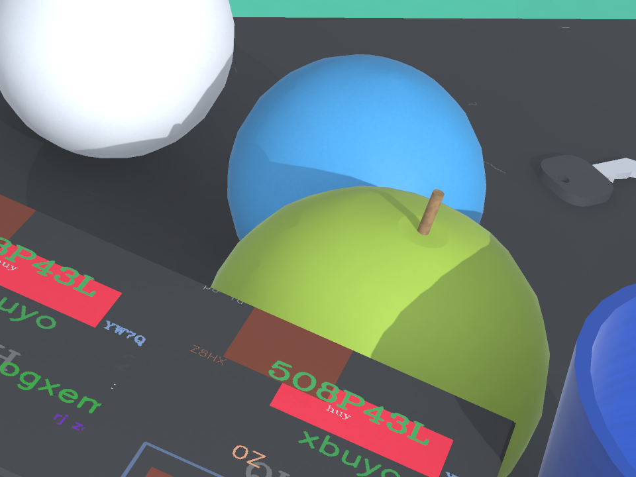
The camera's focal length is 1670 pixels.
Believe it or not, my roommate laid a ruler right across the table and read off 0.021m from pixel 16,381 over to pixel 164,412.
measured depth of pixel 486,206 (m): 0.424
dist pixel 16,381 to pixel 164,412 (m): 0.021
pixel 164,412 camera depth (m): 0.236
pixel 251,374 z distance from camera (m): 0.248
